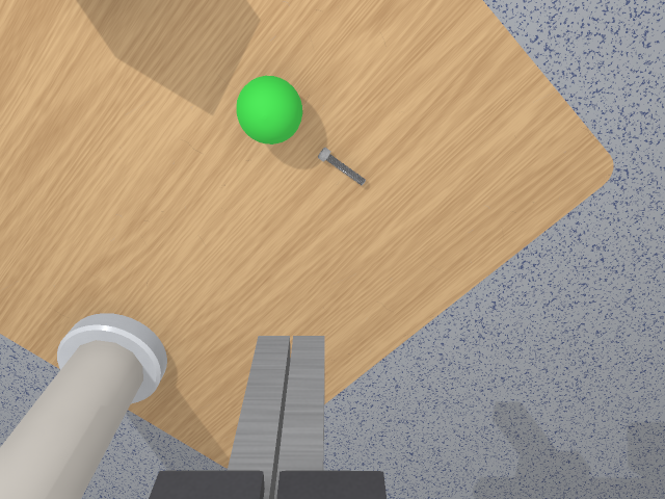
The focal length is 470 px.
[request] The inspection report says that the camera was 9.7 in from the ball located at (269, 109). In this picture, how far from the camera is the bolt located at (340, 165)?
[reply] 11.5 in.
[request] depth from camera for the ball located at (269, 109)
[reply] 9.7 in.
